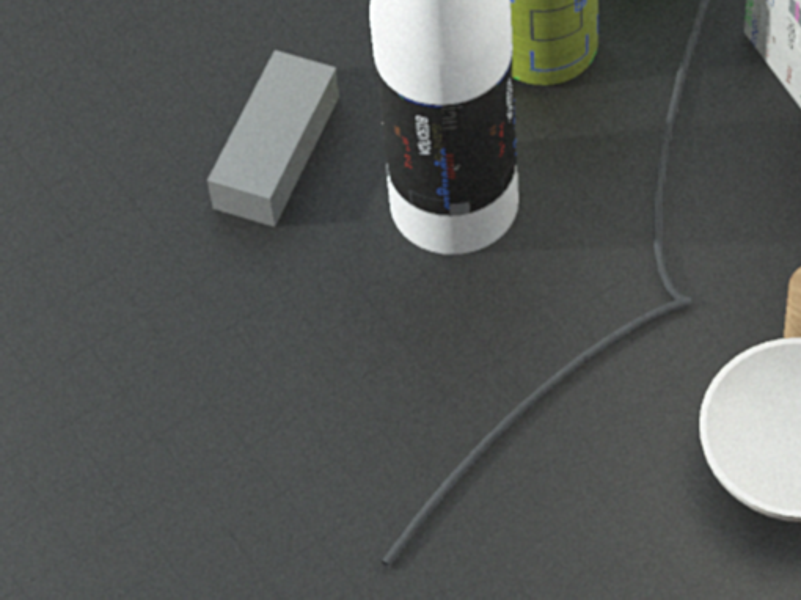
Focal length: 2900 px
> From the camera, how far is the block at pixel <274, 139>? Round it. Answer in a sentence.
The block at pixel <274, 139> is at a depth of 1.7 meters.
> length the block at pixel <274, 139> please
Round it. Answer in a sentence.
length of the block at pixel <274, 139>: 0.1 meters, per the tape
The span of the block at pixel <274, 139> along its longest direction is 0.1 meters.
